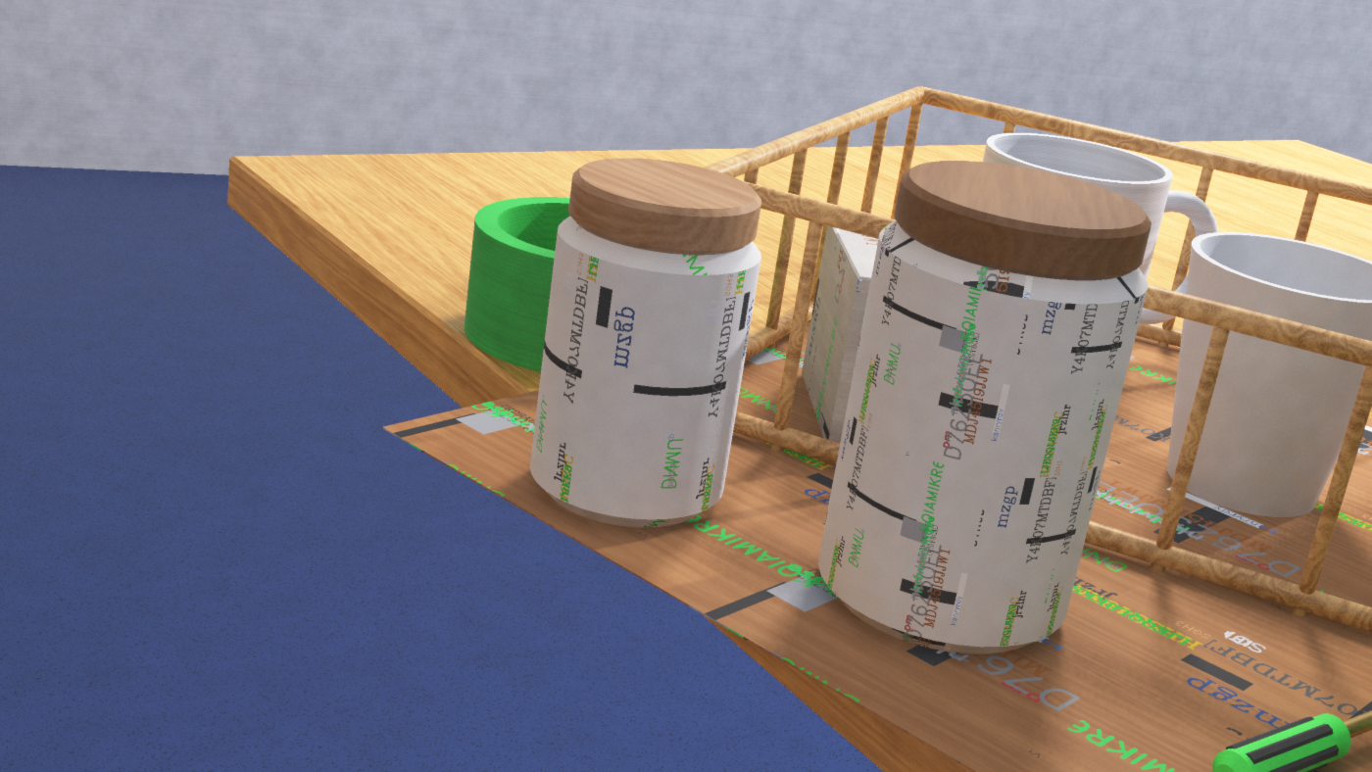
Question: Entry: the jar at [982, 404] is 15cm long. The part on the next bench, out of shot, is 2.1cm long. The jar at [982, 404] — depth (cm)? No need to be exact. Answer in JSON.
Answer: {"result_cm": 49}

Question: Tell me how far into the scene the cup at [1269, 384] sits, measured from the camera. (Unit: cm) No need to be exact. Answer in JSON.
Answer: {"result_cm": 64}

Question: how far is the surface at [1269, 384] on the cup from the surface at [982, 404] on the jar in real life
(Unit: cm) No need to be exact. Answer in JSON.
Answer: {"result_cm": 20}

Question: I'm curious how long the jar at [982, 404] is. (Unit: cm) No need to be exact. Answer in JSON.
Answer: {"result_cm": 15}

